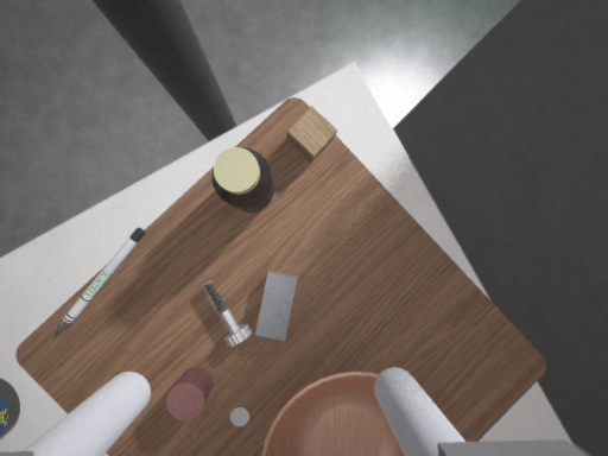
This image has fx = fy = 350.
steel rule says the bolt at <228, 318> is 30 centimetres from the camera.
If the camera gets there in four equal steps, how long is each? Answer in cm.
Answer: 7.5 centimetres.
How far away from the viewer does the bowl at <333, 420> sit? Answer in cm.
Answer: Approximately 31.5 centimetres.
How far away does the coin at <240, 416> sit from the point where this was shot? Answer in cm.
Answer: Approximately 31.3 centimetres.
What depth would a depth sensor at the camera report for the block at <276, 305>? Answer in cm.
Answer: Approximately 30 centimetres.
